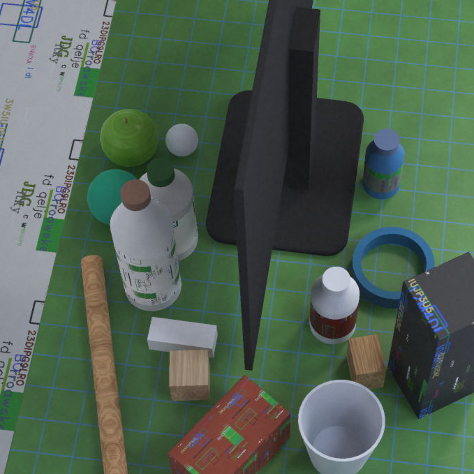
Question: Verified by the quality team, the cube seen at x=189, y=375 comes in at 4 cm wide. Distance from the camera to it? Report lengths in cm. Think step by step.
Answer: Actual size ≈ 4.0 cm (as stated)
Edges: (169, 375), (209, 375)
Apparent size = 209 - 169 = 40 px
Focal length ≈ 1280 px
Depth = focal length × actual size / apparent size = 1280 × 4.0 / 40 = 128.0 cm
